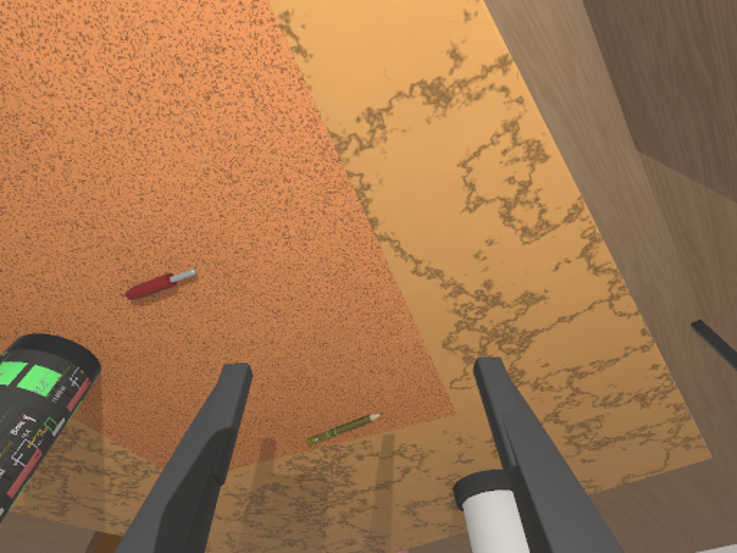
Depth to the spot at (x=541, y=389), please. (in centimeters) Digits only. 33.1
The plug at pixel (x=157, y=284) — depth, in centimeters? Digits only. 22.5
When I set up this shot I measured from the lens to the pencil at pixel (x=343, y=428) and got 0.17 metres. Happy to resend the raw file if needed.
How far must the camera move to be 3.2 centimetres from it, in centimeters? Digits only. 13.8
